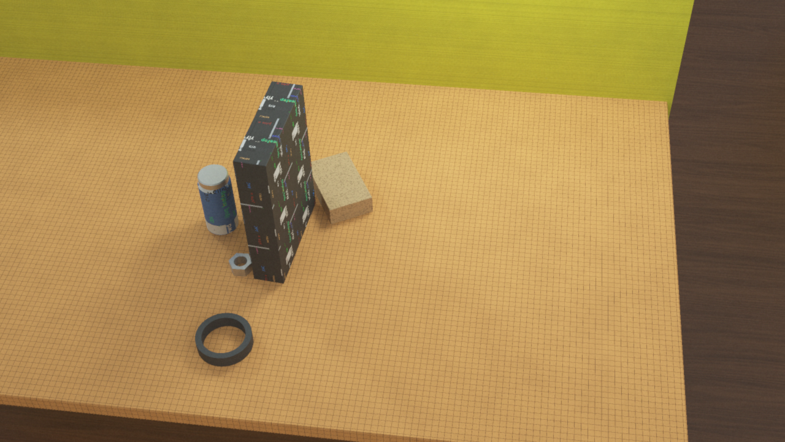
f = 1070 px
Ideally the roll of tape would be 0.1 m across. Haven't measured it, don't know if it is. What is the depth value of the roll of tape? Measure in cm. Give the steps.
True size ≈ 9.9 cm
Endpoints: (195, 339), (252, 339)
Size in pixels = 252 - 195 = 57 px
Distance from the camera = focal length * true size / size in pixels = 1070 * 9.9 / 57 = 185.8 cm
